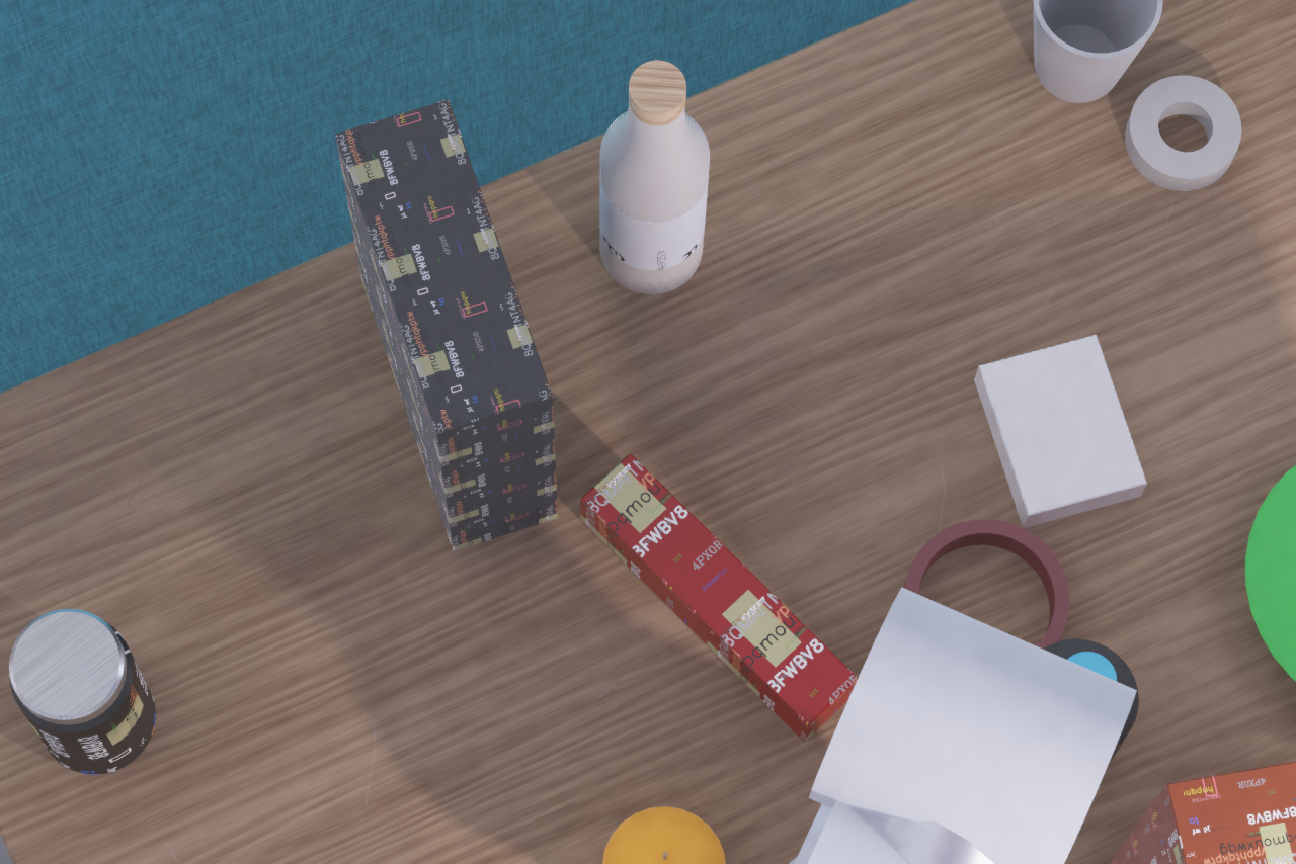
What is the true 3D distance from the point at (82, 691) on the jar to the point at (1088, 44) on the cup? around 0.71 metres
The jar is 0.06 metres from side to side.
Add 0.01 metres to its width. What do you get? 0.07 metres
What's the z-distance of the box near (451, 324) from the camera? around 1.73 metres
